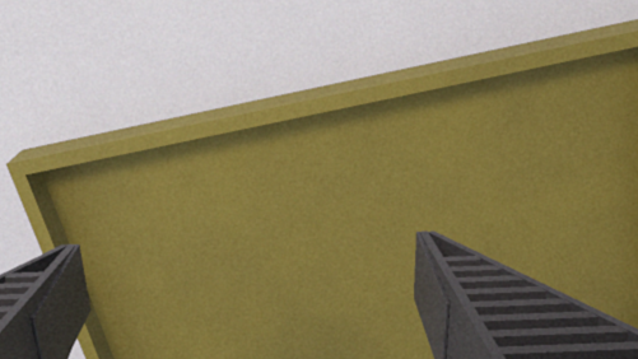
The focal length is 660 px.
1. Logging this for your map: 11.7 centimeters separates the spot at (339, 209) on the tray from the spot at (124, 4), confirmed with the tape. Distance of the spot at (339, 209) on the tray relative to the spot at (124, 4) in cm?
11.7
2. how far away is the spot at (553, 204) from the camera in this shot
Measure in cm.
28
